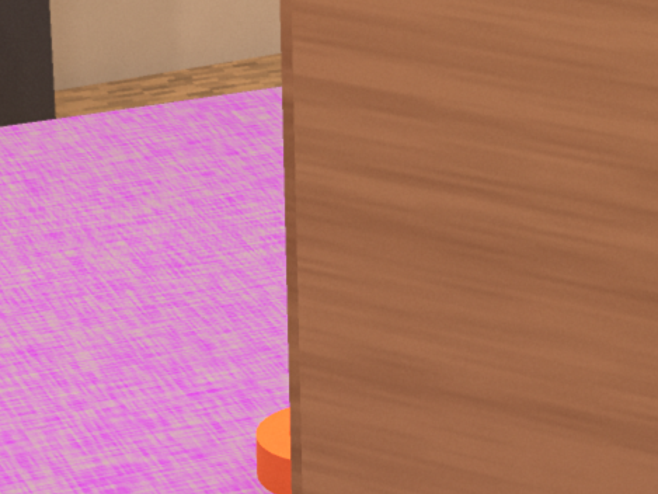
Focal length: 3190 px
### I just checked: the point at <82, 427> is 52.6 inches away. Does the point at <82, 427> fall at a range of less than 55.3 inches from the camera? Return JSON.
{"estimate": true}

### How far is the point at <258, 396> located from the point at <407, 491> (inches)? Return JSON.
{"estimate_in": 14.7}

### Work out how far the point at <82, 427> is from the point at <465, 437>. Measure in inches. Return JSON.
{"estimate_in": 15.4}

